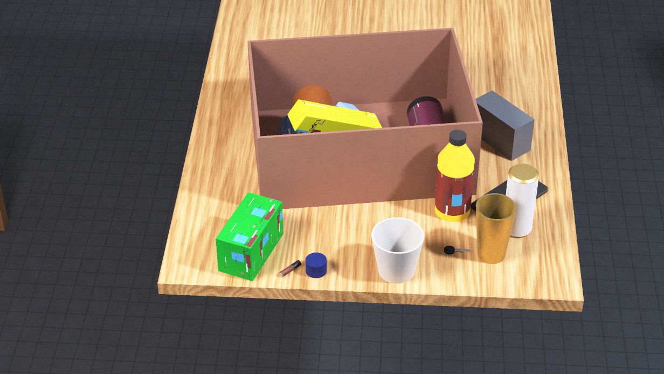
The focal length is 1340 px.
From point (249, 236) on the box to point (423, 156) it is 0.36 m.
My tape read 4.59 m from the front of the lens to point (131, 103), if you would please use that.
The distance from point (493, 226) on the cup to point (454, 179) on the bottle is 0.14 m.
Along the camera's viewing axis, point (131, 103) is 4.59 m out.
